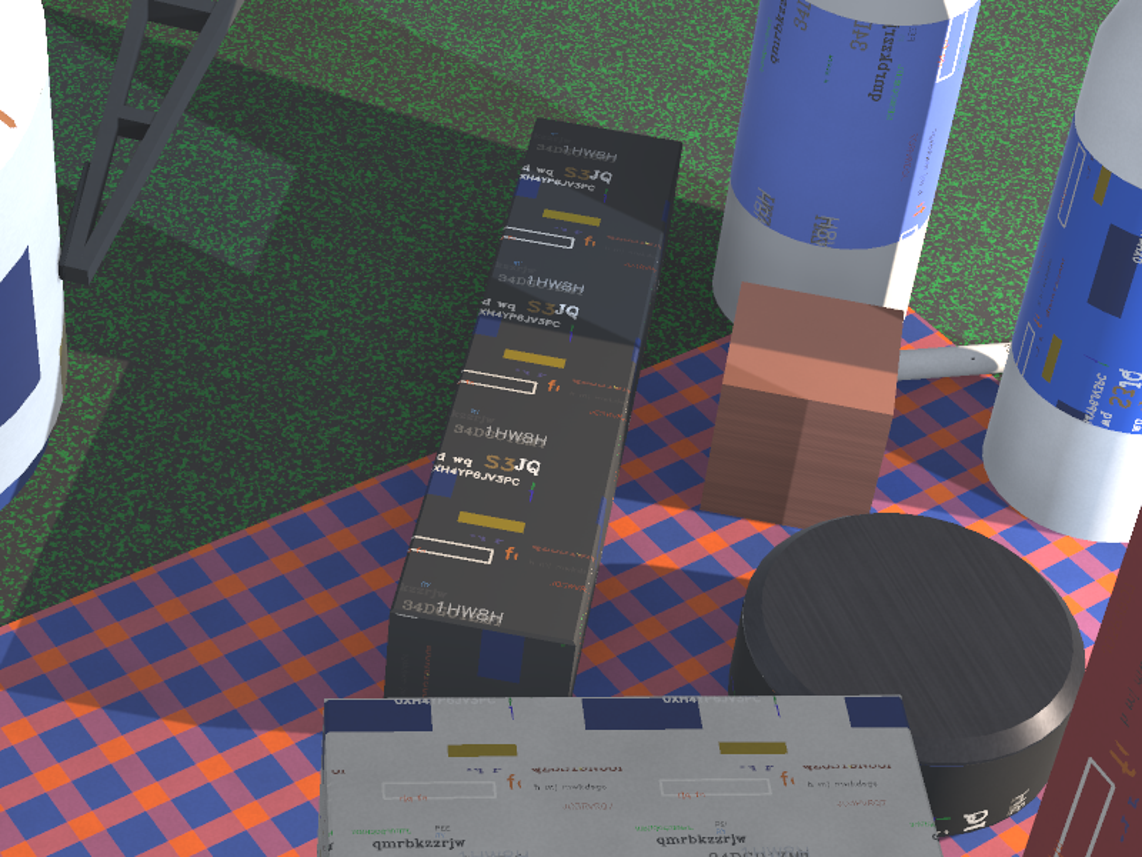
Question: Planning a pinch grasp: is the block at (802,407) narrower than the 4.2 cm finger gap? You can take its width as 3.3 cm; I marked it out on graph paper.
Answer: Yes

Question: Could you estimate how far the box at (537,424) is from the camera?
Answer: The box at (537,424) is at a depth of 47.1 cm.

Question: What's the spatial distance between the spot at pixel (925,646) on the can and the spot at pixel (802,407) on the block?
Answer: As the crow flies, the spot at pixel (925,646) on the can to the spot at pixel (802,407) on the block is 5.9 cm.

